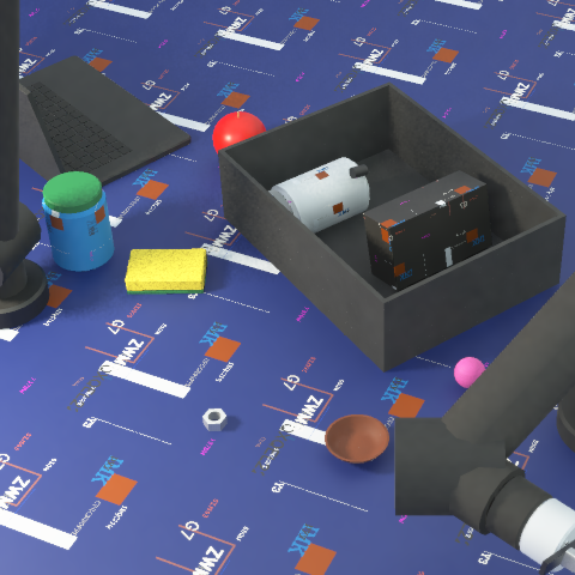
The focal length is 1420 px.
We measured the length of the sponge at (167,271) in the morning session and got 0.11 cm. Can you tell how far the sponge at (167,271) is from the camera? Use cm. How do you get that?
0.11 cm can't be right, so I'll go by the picture.
Real size ≈ 10.9 cm
Opposite edges: (127, 271), (206, 271)
Size in pixels = 206 − 127 = 79 px
Depth = focal length × real size / size in pixels = 1420 × 10.9 / 79 = 195.9 cm
